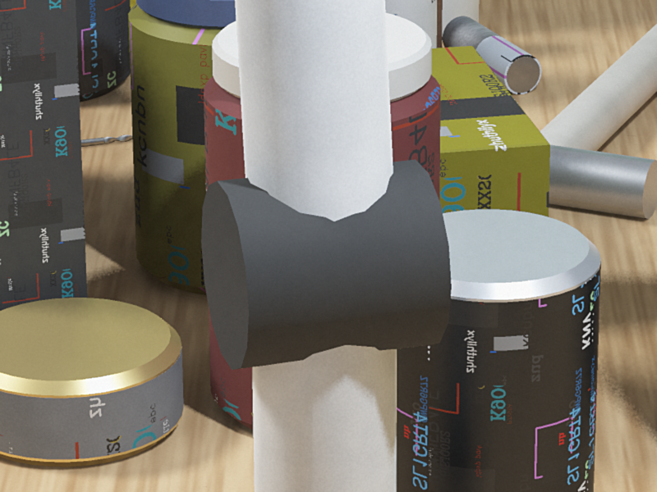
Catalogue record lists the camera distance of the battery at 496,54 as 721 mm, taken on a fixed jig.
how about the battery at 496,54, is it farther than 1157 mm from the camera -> No
